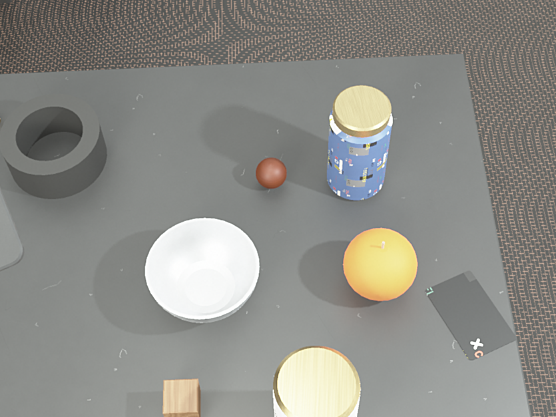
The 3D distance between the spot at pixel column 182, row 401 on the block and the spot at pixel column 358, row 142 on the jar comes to 30 cm.
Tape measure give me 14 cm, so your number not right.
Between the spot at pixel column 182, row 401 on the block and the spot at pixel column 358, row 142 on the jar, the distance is 14 cm.
